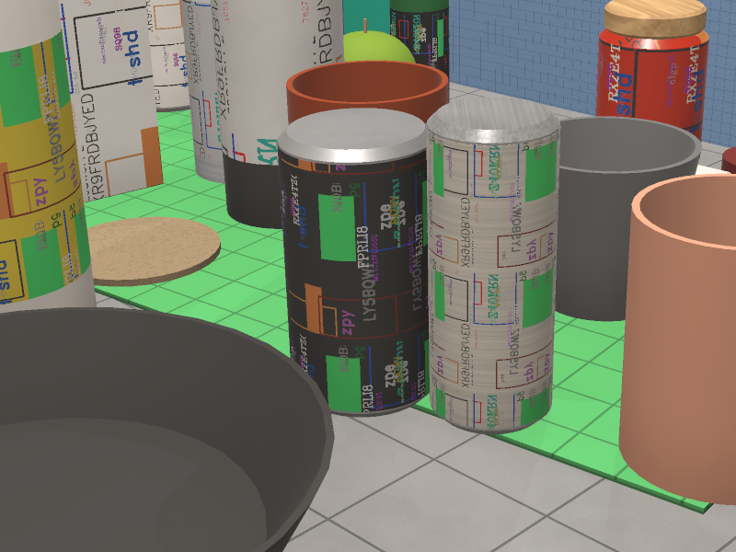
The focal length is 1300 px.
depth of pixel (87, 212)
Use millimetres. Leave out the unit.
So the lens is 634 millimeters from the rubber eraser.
809
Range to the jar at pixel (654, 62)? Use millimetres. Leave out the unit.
809
